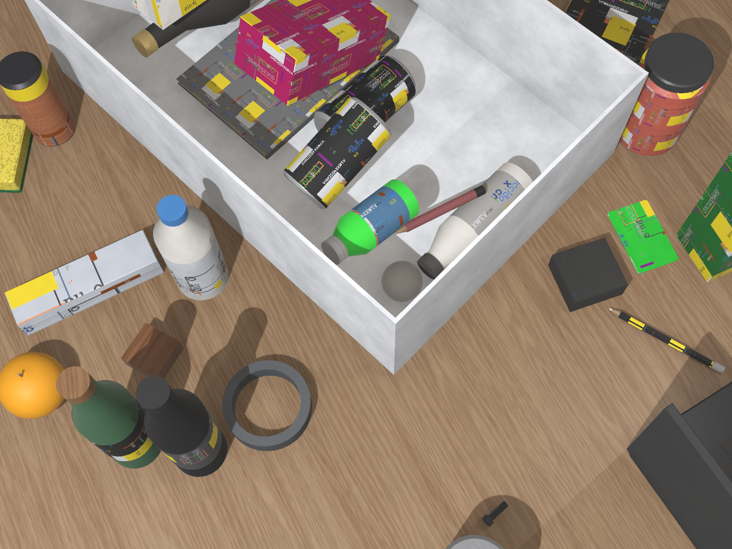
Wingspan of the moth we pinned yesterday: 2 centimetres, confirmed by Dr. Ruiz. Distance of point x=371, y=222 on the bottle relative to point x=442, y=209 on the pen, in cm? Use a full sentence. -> The 3D distance between point x=442, y=209 on the pen and point x=371, y=222 on the bottle comes to 10cm.
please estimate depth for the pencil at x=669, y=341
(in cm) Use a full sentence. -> The depth of the pencil at x=669, y=341 is 106.5cm.
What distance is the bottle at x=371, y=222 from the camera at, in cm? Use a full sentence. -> The range from the camera to the bottle at x=371, y=222 is 102cm.
